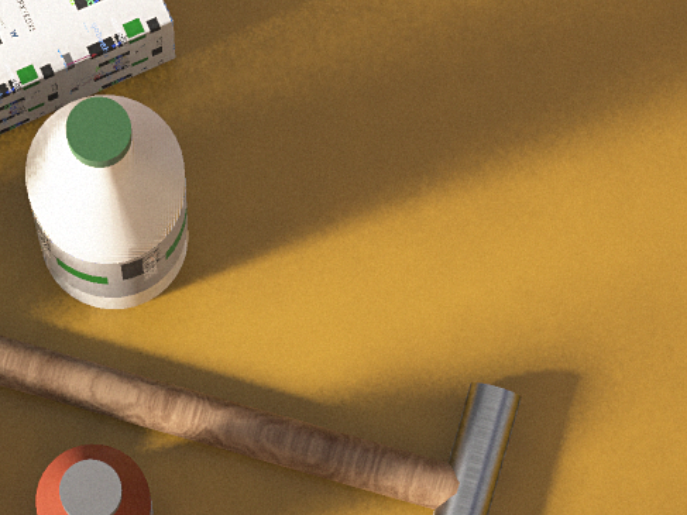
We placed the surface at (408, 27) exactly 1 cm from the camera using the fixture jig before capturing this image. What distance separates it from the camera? About 259 cm, going by the photo. Is 1 cm a typo?
